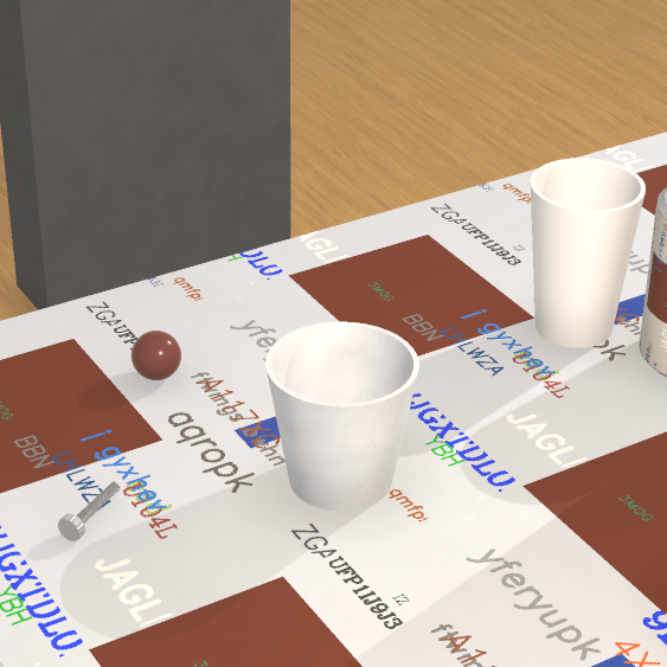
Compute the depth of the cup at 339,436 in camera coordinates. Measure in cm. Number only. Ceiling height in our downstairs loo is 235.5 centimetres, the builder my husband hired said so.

96.1

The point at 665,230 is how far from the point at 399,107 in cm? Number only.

214.9

